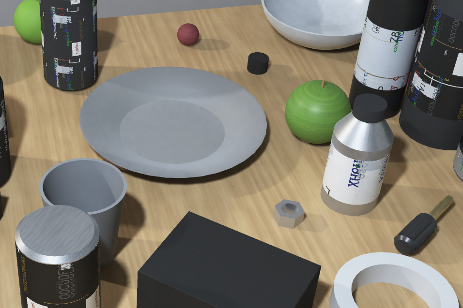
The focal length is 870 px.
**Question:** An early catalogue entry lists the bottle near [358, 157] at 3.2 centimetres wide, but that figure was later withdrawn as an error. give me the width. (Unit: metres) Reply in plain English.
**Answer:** I'd say 0.056 m.

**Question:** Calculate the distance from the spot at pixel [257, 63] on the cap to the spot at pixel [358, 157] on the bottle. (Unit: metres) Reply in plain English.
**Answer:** My estimate is 0.264 m.

